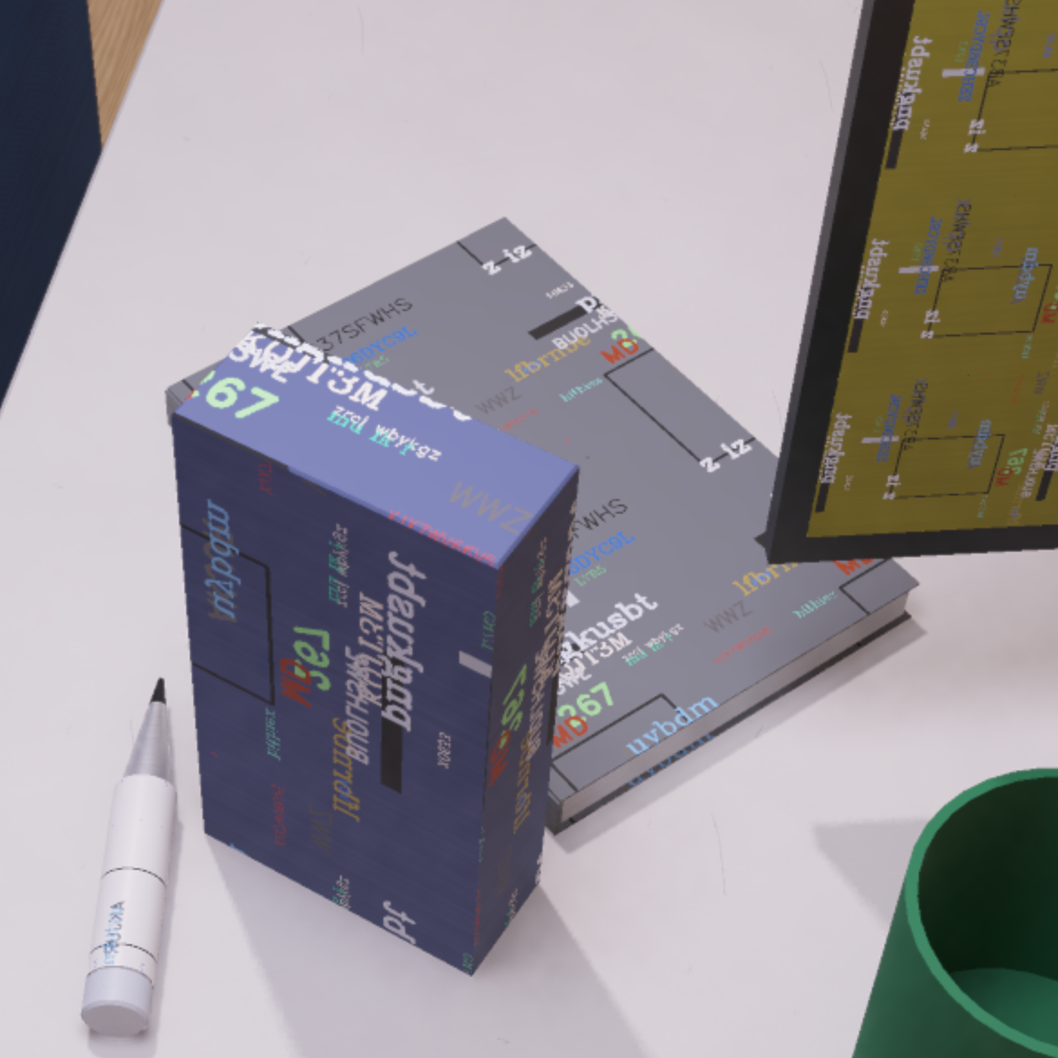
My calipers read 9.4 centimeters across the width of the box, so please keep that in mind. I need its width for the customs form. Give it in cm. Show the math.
Physical span ≈ 9.4 cm (your figure)
No estimate is needed, so the answer is 9.4 cm.
